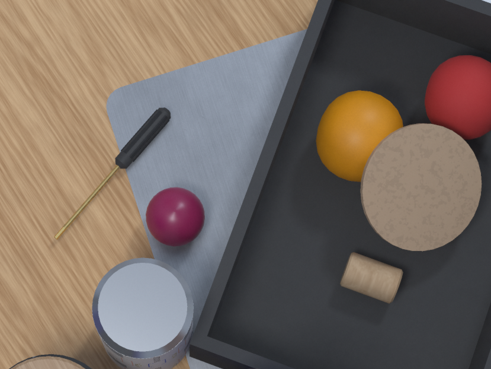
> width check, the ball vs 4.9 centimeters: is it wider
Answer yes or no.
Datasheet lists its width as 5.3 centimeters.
yes
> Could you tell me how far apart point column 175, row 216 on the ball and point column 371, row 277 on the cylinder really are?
18.5 centimeters
